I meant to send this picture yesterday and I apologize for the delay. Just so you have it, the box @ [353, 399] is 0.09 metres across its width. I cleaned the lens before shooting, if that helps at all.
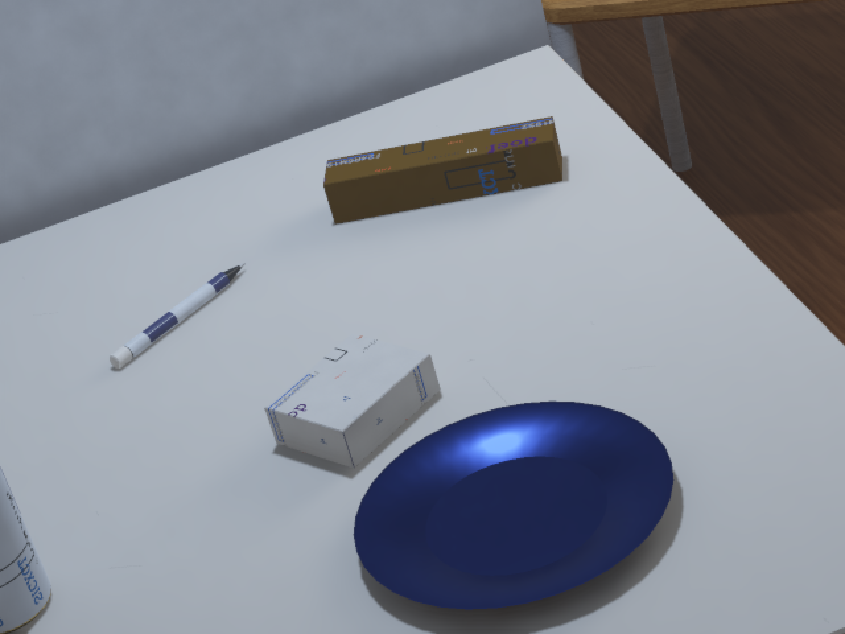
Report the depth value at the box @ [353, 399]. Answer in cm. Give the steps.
True size ~ 9.0 cm, as given
Opposite edges: (296, 449), (411, 350)
Size in the image = sqrt((411 - 296)**2 + (449 - 350)**2) = 152 px
Focal length ~ 2180 px
Distance = focal length * true size / size in the image = 2180 * 9.0 / 152 = 129.1 cm
